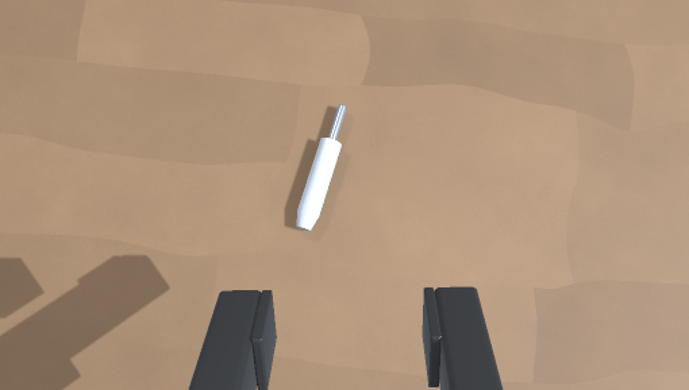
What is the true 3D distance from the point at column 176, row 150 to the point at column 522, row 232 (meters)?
around 0.158 m
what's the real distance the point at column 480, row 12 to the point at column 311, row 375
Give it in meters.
around 0.185 m
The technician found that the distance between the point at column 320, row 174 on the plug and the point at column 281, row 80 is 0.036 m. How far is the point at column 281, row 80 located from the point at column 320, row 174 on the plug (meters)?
0.036 m
